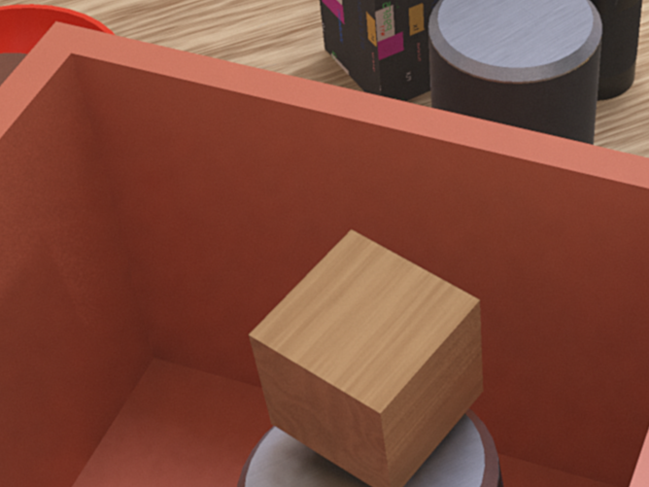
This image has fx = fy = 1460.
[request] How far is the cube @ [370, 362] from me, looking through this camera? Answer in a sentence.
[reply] The camera is separated from the cube @ [370, 362] by 425 mm.
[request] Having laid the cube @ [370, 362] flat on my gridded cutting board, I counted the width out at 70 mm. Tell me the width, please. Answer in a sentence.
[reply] The physical width of the cube @ [370, 362] comes out to 70 mm.
